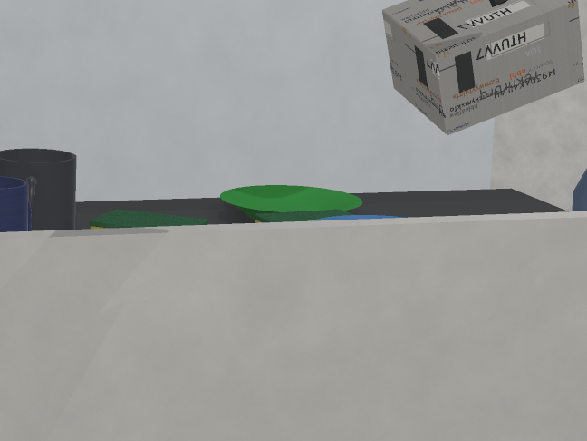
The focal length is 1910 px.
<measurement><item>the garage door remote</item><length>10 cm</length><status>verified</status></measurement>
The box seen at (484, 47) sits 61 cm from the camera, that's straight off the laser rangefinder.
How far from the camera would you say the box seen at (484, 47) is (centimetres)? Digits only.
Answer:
61
